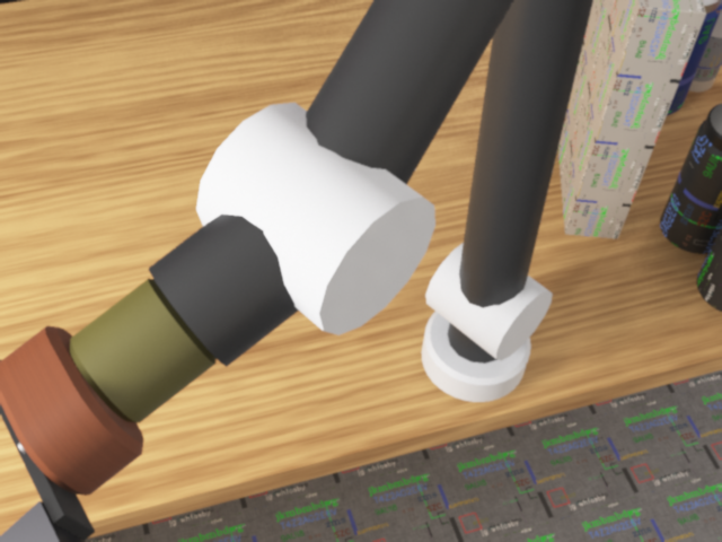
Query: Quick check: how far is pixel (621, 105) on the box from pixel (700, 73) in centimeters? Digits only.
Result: 31.5
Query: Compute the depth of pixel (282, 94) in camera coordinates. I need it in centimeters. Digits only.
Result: 111.9
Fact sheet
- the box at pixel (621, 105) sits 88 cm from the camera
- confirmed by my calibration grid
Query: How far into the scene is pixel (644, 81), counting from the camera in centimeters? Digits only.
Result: 85.8
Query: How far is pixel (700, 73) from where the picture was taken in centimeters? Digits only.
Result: 114.2
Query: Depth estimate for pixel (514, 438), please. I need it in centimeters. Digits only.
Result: 167.6
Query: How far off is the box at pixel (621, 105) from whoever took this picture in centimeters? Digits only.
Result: 88
